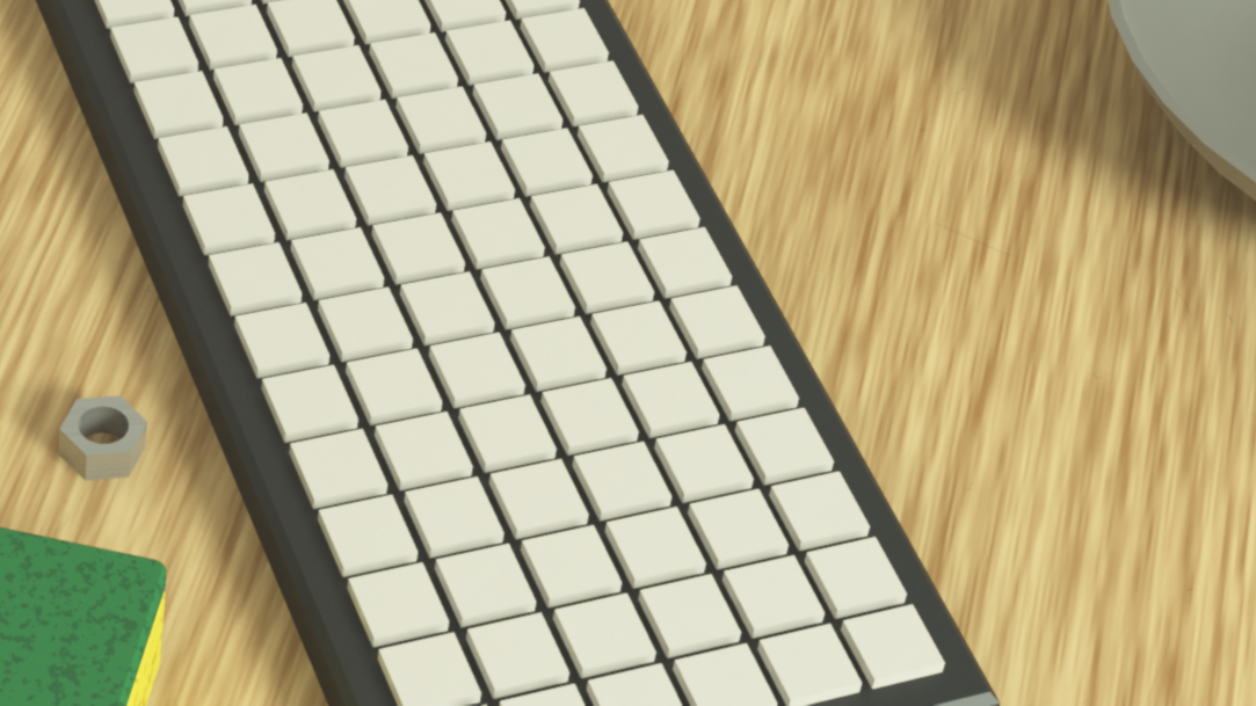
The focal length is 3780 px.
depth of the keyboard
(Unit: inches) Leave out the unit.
32.8
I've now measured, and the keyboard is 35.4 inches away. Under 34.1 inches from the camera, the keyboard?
no
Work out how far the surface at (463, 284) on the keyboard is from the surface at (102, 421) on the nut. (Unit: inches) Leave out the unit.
3.6
